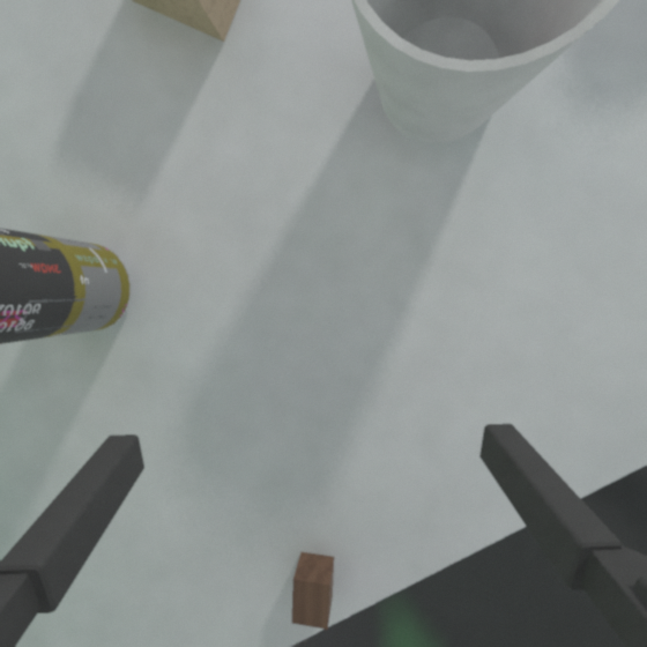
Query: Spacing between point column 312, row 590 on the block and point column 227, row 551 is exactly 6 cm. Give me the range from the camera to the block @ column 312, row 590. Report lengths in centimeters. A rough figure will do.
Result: Roughly 19 cm.
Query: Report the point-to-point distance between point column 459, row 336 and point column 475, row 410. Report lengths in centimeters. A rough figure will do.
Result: Roughly 4 cm.
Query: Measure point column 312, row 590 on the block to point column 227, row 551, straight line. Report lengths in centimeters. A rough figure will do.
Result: 6 cm.
